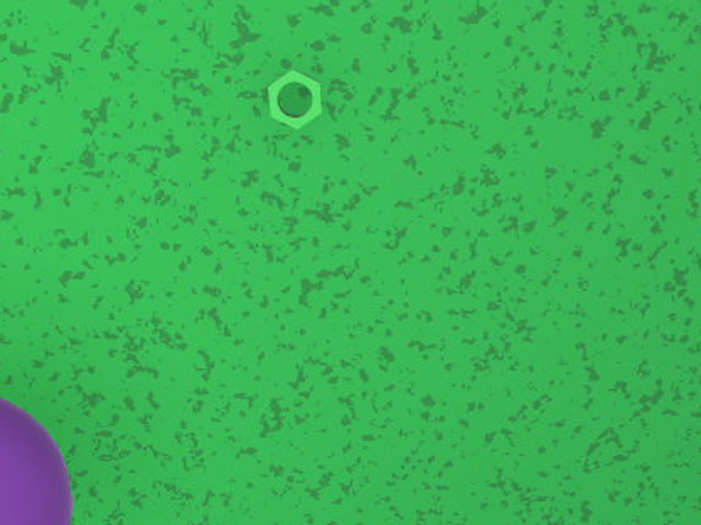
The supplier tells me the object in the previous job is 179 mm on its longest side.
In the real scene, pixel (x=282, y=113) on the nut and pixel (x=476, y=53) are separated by 52 mm, point to point.
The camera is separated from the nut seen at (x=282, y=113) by 160 mm.
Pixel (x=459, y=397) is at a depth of 198 mm.
